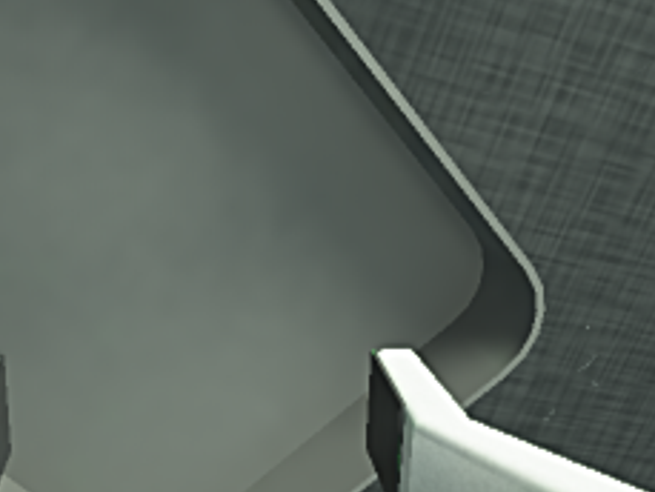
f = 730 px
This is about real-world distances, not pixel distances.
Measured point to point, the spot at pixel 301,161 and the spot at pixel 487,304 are 10.5 cm apart.
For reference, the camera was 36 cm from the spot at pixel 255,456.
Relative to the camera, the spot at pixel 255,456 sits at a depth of 36 cm.
